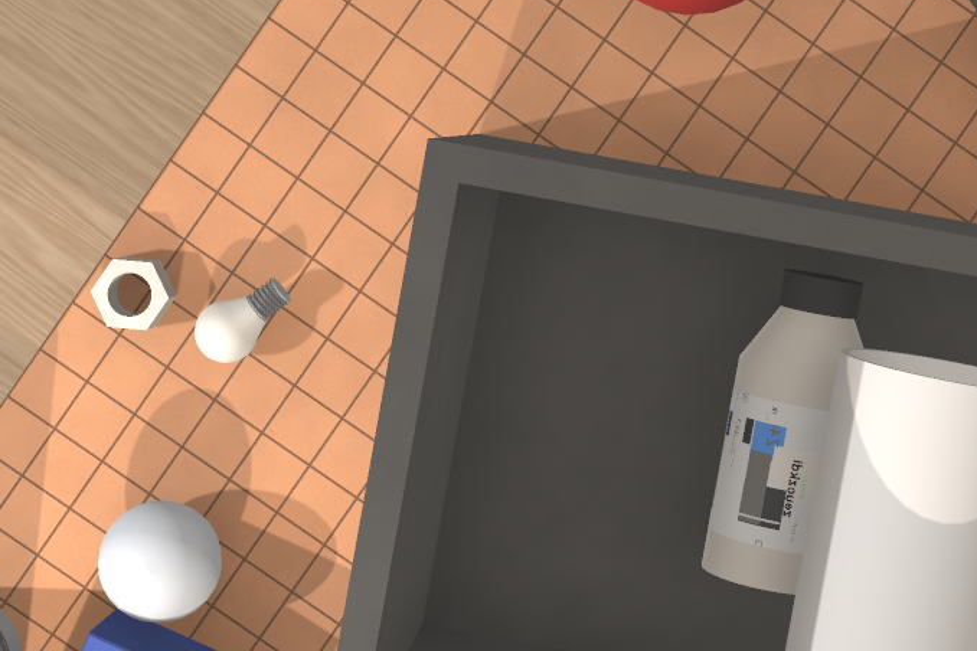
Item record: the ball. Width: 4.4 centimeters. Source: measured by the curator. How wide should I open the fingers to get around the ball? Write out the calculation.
True size = 4.4 cm, as given
So the width is 4.4 cm.
